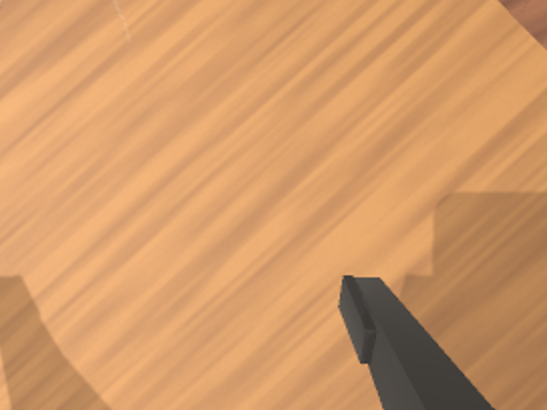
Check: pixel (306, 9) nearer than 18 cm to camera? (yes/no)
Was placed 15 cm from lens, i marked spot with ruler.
Yes
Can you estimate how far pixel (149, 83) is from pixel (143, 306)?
5 cm
